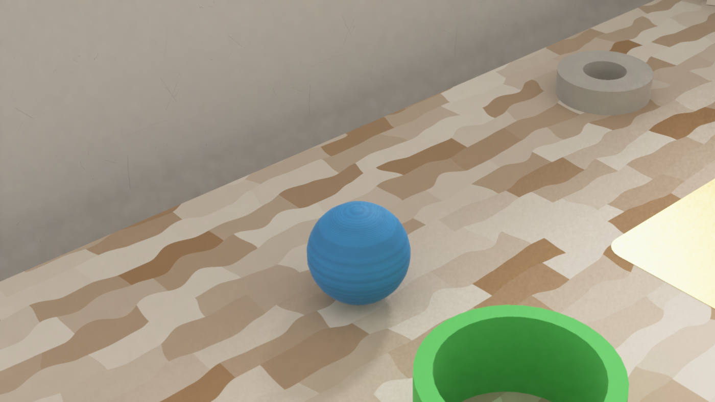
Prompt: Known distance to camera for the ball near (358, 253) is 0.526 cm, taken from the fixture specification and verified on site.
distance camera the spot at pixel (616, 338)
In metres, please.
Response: approximately 0.533 m

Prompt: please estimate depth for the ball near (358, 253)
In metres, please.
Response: 0.526 cm can't be right. It looks like about 0.526 m.

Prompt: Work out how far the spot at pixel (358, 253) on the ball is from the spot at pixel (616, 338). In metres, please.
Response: approximately 0.143 m

